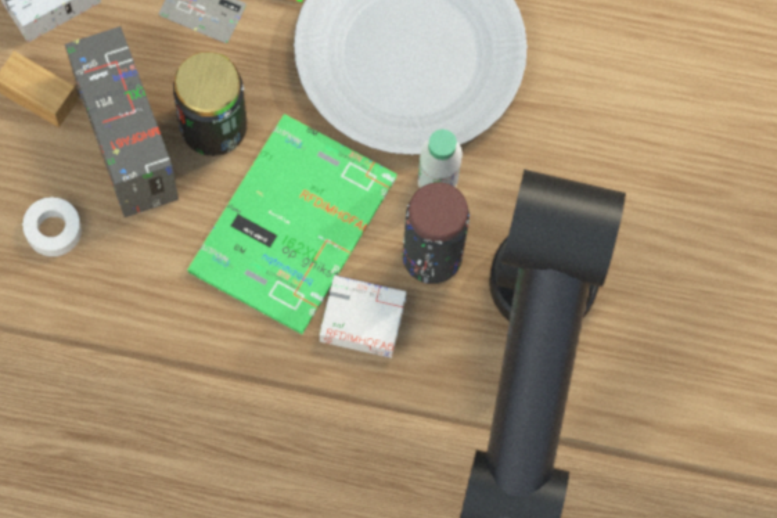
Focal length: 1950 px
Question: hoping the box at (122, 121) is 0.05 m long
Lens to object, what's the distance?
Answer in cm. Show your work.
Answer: Real size ≈ 19.2 cm
Endpoints: (91, 34), (153, 206)
Size in pixels = √((153 - 91)² + (206 - 34)²) = 183 px
Depth = focal length · real size / size in pixels = 1950 · 19.2 / 183 = 204.6 cm
